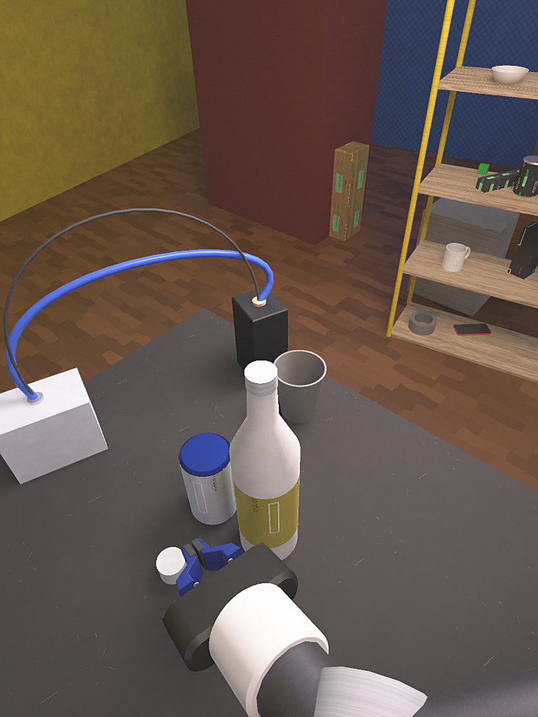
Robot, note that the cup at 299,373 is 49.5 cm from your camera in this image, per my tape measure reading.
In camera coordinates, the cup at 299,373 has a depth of 49.5 cm.
